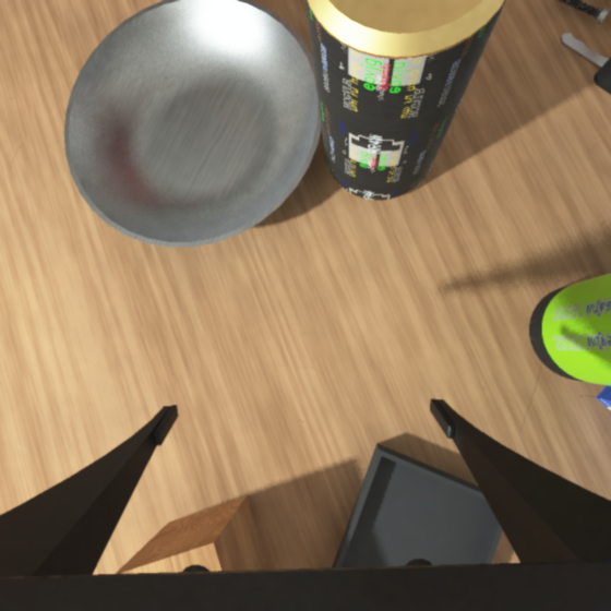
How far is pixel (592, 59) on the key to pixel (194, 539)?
About 13.4 in
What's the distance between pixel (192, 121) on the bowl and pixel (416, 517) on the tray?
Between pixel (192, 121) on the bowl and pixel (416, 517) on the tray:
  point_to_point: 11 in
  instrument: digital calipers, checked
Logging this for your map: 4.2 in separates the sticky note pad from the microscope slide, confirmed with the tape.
11 in
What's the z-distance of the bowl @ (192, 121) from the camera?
About 10 in
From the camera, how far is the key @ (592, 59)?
About 9 in
